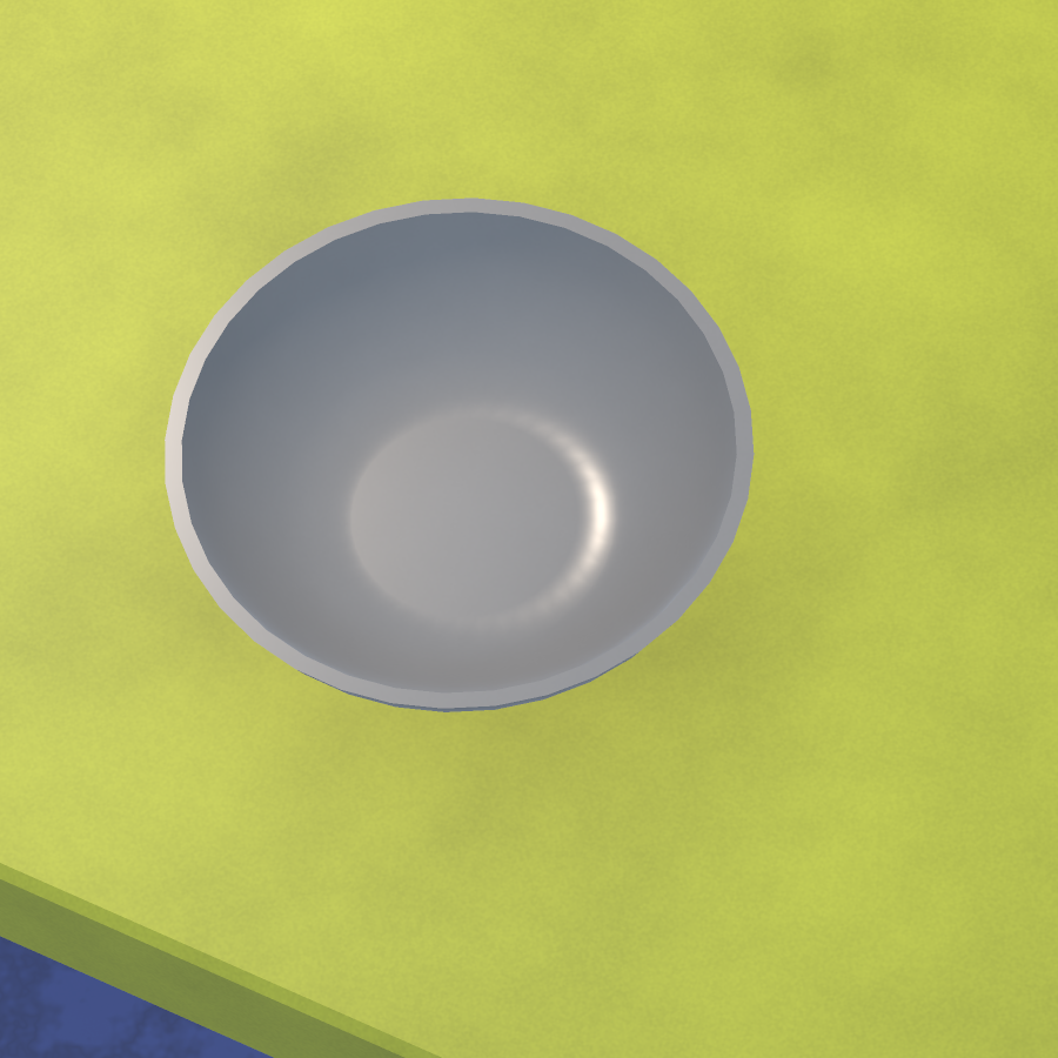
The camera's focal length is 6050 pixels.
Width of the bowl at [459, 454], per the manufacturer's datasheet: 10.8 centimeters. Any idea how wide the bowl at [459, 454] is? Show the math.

Physical size ≈ 10.8 cm (as stated)
Answer: 10.8 cm
